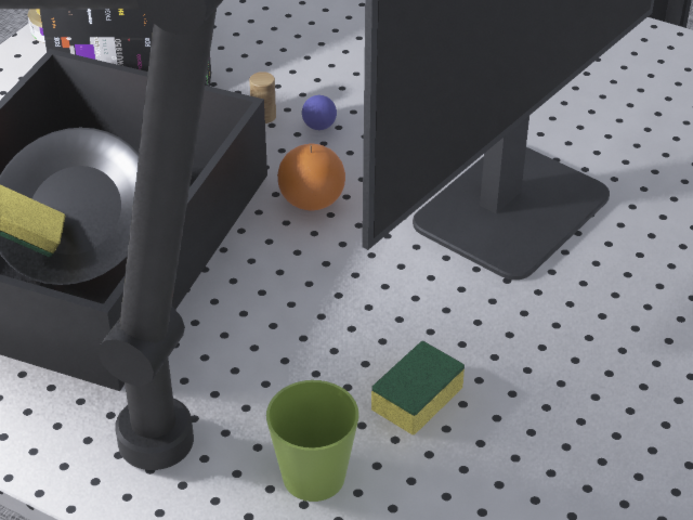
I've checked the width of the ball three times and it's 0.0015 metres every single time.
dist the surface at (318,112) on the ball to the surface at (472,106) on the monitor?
Approximately 0.36 metres.
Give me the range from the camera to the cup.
The camera is 1.44 metres from the cup.
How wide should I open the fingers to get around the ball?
About 0.04 metres, going by the photo. Is 0.0015 metres a typo?
